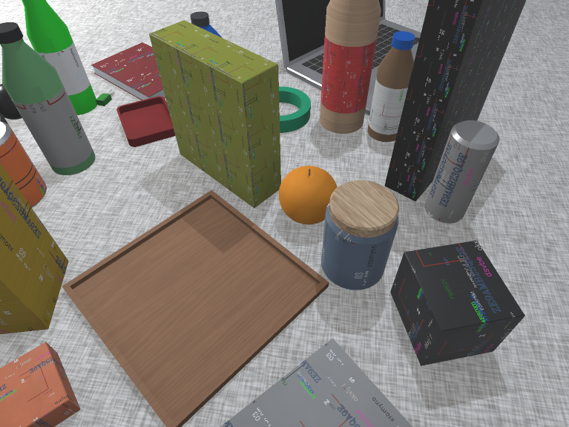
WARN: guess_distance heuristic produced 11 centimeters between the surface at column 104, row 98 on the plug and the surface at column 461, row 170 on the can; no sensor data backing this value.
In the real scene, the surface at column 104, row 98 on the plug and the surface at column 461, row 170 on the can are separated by 61.7 centimeters, point to point.
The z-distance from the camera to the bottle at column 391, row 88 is 59.4 centimeters.
